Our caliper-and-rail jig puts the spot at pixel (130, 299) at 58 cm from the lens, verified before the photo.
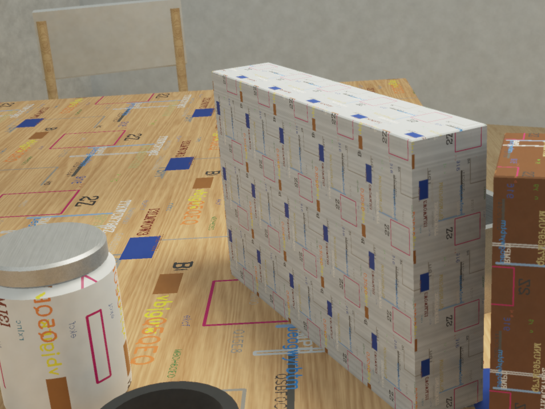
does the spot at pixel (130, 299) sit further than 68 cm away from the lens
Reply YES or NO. NO
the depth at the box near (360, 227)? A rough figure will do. 42 cm.
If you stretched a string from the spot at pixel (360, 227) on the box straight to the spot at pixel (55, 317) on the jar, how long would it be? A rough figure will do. It comes to 16 cm.
